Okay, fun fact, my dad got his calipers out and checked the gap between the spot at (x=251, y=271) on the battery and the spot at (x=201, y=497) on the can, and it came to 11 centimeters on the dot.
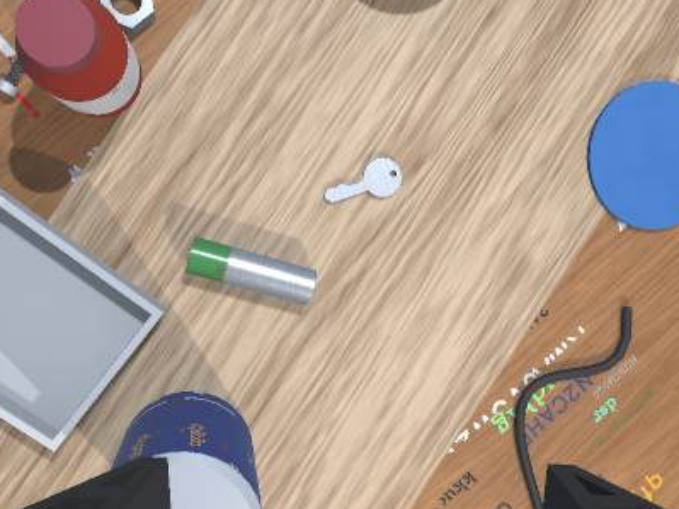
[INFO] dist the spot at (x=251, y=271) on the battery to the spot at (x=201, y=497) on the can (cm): 11
